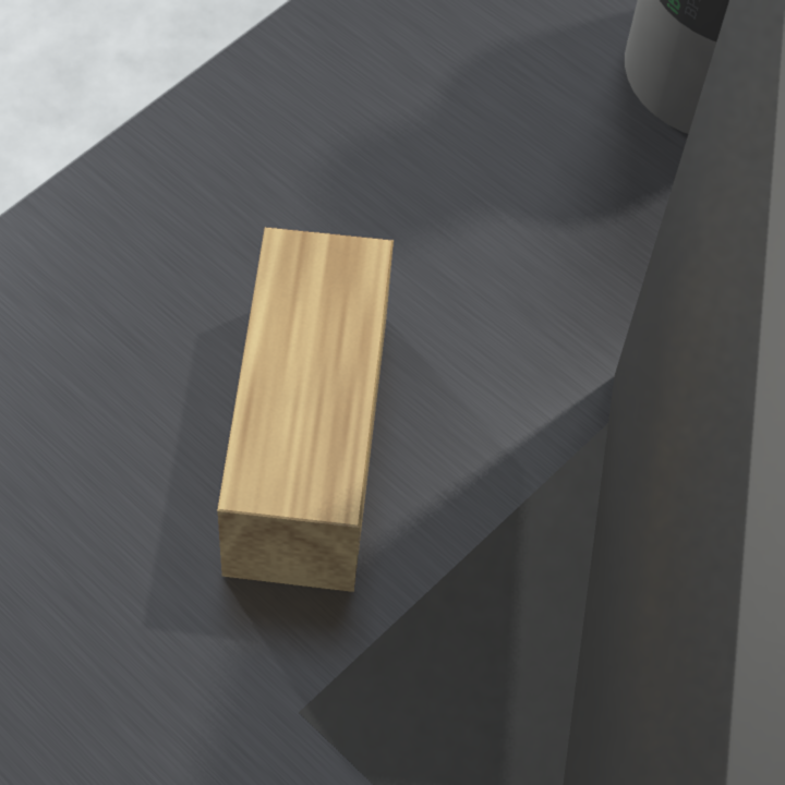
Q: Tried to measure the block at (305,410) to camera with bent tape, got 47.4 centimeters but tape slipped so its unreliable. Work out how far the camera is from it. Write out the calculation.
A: Actual size ≈ 9.2 cm
Endpoints: (282, 582), (323, 233)
Size in pixels = √((323 - 282)² + (582 - 233)²) = 351 px
Focal length ≈ 1750 px
Distance from the camera = focal length × actual size / size in pixels = 1750 × 9.2 / 351 = 45.9 cm
